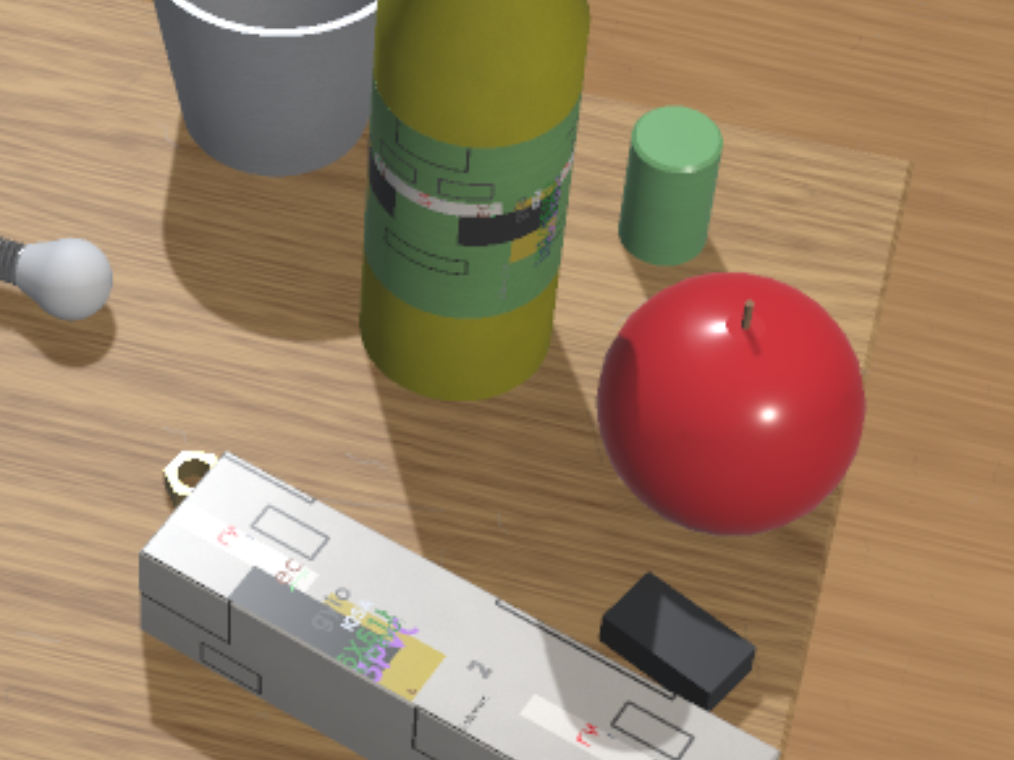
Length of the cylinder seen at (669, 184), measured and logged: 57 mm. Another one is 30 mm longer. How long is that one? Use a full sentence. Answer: That comes to 87 mm.
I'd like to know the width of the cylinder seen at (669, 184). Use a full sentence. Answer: The true width of the cylinder seen at (669, 184) is 31 mm.
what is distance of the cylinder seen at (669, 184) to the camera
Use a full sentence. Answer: Measured from the camera, the cylinder seen at (669, 184) is 1190 mm away.
